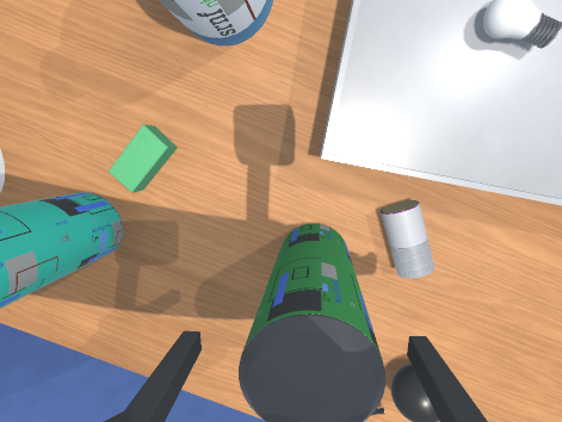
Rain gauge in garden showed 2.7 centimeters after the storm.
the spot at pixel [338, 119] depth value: 20.1 centimeters
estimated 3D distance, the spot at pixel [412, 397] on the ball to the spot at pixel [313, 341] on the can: 16.9 centimeters
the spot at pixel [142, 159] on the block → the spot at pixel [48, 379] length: 61.8 centimeters
